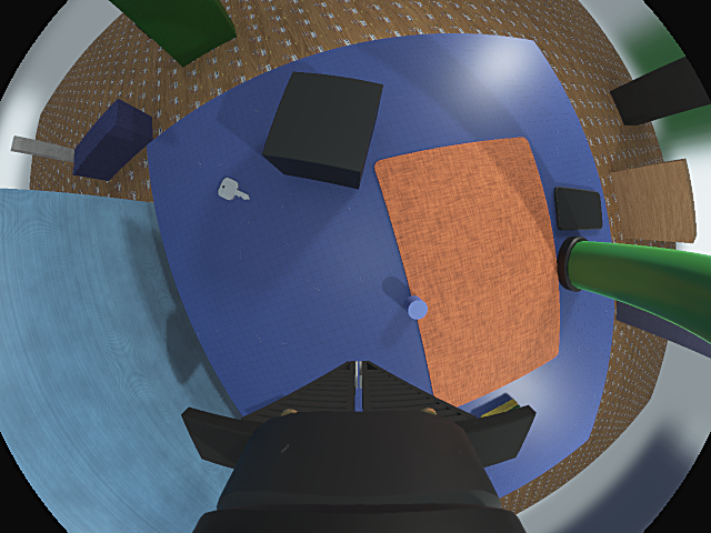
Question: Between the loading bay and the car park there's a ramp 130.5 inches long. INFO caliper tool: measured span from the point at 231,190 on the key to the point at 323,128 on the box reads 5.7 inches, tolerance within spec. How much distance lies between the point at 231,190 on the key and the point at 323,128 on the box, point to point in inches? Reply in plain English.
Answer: Based on your figure, 5.7 inches.

